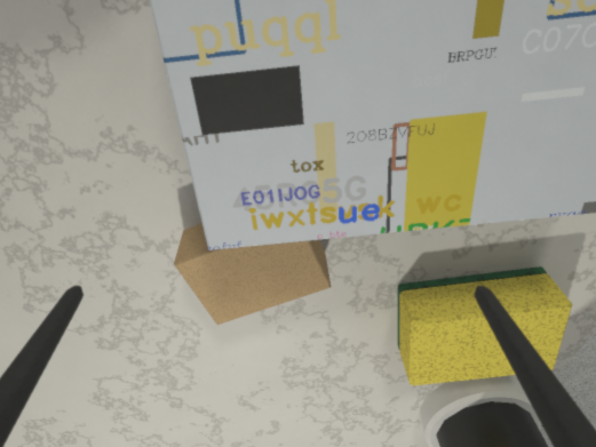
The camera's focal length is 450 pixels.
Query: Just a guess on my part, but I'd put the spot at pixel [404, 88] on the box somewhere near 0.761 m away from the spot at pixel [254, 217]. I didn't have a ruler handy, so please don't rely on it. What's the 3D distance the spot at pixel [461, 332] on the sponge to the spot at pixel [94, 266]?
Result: About 0.226 m
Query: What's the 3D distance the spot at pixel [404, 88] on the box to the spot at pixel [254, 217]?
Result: About 0.071 m
